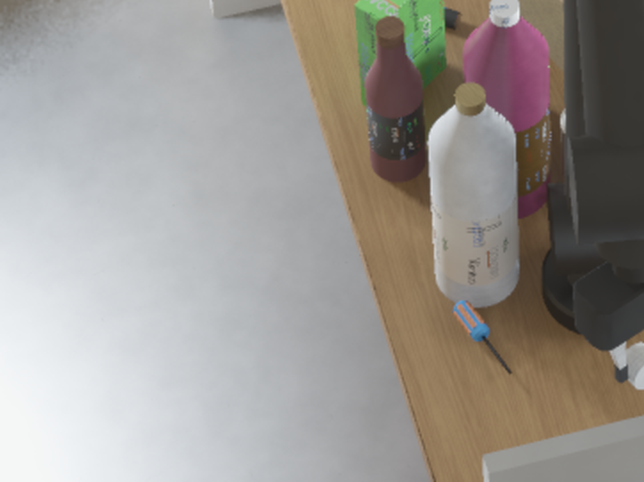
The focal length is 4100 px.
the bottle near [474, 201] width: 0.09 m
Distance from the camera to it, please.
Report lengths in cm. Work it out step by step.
Actual span ≈ 9.0 cm (your figure)
Endpoints: (430, 196), (516, 193)
Apparent span = √((516 - 430)² + (196 - 193)²) = 86 px
Depth = focal length · actual span / apparent span = 4100 · 9.0 / 86 = 429.1 cm
